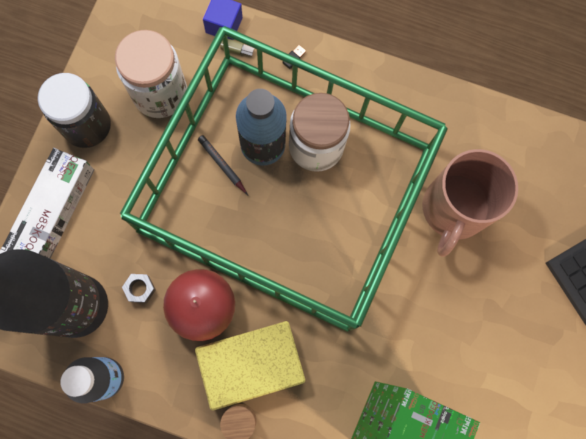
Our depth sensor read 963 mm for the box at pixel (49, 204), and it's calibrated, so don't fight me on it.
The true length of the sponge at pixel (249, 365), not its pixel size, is 137 mm.
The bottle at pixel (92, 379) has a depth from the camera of 835 mm.
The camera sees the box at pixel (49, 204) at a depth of 963 mm.
